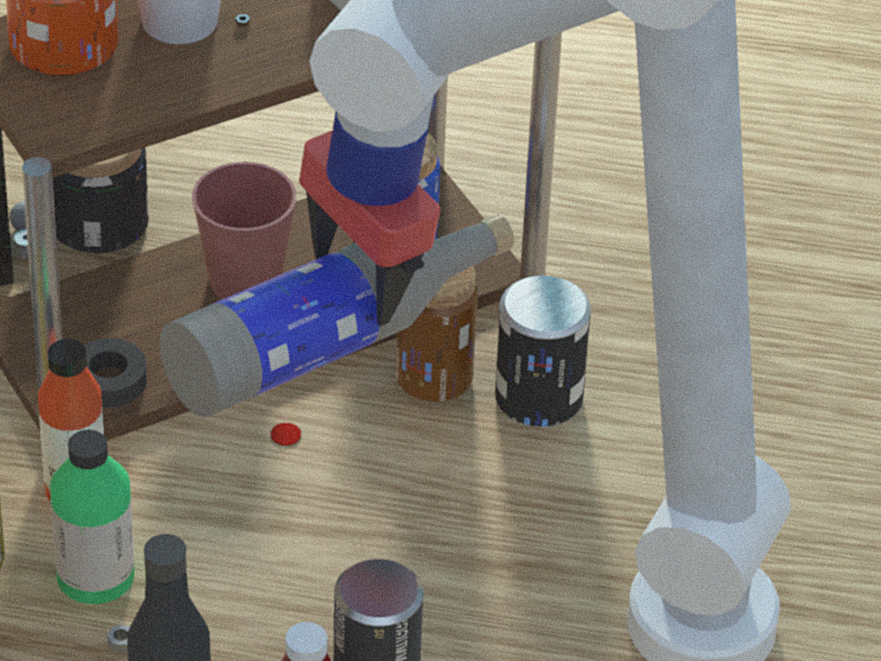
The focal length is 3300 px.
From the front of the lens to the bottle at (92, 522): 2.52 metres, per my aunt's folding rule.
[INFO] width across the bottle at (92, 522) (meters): 0.06
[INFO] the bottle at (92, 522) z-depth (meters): 2.52
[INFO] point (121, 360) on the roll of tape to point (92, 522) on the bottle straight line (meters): 0.25
